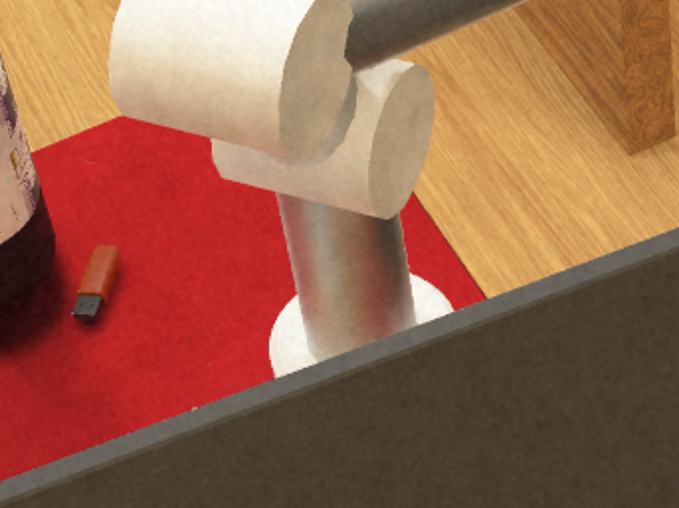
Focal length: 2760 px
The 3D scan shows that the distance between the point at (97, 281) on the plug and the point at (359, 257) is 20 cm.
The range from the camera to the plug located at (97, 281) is 135.7 cm.
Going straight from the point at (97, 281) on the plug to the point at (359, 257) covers 20 cm.
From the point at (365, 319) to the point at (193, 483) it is 49.7 cm.
